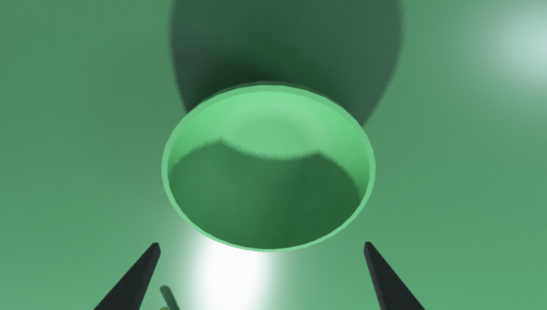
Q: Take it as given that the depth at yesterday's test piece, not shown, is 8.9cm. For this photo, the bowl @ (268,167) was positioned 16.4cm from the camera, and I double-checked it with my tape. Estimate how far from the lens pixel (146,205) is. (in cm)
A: 18.3cm.
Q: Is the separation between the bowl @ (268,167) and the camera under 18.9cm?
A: Yes.
